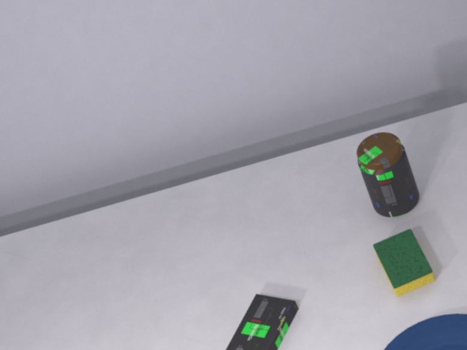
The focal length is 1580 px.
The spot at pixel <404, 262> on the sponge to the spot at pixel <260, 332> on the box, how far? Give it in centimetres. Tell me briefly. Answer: Roughly 24cm.
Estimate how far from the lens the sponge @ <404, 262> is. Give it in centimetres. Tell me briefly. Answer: Maybe 240cm.
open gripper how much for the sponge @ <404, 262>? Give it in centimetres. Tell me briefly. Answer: Around 7cm across.
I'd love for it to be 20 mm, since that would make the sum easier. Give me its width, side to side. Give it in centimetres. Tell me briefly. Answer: About 7cm.
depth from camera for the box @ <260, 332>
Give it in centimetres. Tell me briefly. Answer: Roughly 238cm from the viewpoint.
